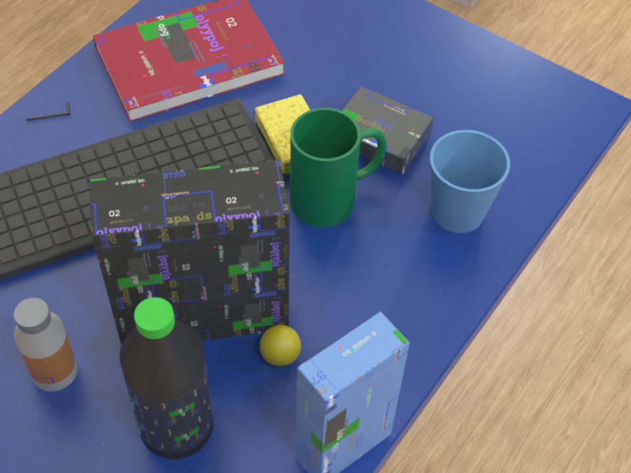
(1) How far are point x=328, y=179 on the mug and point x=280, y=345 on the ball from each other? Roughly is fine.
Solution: 18 cm
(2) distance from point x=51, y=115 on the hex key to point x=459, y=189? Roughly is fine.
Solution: 48 cm
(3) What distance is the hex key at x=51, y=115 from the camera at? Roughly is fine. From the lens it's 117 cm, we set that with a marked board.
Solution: 117 cm
